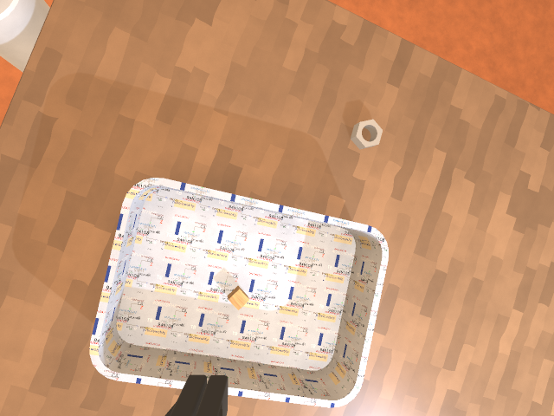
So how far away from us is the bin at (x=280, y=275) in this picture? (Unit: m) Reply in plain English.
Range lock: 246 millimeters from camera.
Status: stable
The range from the camera to the bin at (x=280, y=275) is 0.246 meters.
